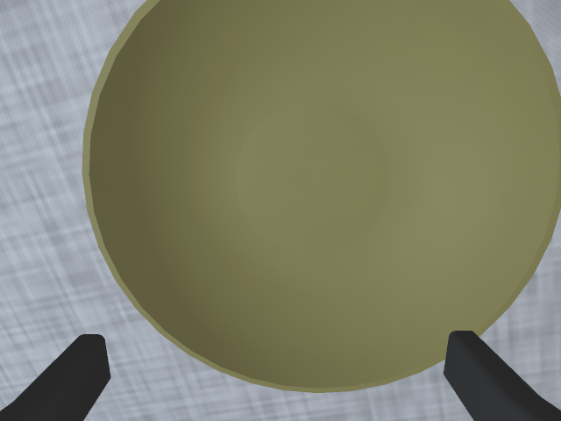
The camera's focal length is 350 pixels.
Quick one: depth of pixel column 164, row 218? 17.5 cm.
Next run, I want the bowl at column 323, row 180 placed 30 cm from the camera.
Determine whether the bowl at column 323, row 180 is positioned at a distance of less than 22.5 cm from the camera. Yes.
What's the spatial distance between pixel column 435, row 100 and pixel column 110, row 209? 15.2 cm.
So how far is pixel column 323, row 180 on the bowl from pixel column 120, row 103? 9.9 cm.
